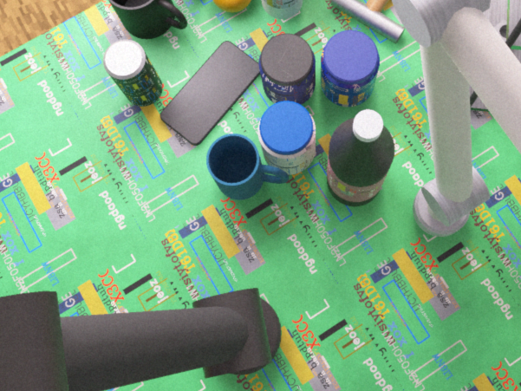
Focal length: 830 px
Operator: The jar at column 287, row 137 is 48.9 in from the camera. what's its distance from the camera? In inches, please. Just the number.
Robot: 48.9
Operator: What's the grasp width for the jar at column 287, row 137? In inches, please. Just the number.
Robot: 3.3
